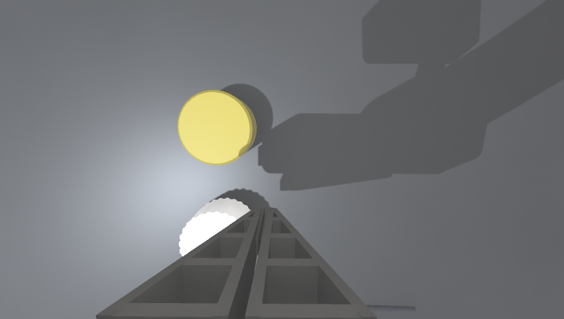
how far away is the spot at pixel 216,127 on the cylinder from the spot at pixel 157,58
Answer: Approximately 7 cm.
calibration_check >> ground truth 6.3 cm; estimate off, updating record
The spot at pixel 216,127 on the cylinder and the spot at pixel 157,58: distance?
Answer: 6.3 cm.
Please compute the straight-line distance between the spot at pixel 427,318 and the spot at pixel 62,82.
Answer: Approximately 30.1 cm.
